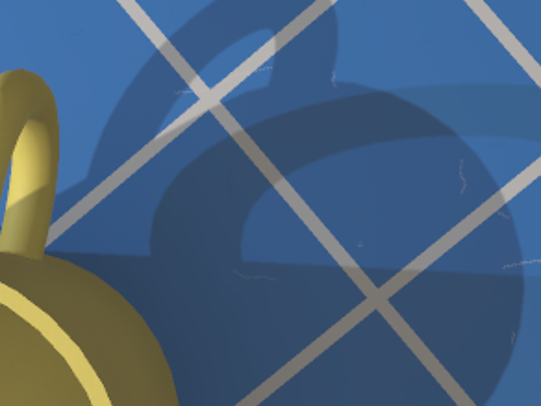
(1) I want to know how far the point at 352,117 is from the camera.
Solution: approximately 31.2 centimetres
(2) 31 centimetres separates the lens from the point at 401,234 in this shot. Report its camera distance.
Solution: 31 centimetres
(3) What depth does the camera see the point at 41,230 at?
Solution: approximately 28.9 centimetres
